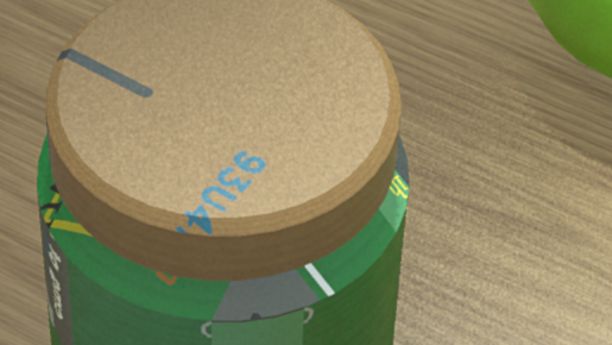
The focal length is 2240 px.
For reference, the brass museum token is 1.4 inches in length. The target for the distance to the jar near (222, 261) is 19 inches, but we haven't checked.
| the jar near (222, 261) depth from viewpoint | 13.6 inches |
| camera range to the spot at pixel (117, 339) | 14.4 inches |
